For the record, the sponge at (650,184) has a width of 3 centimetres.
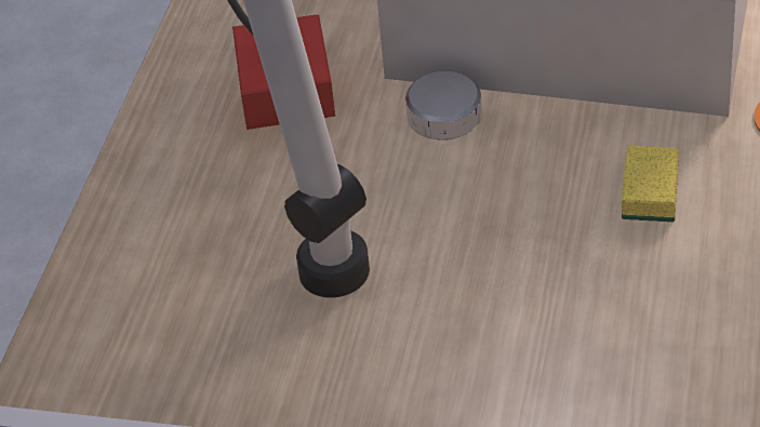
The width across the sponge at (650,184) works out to 3 centimetres.
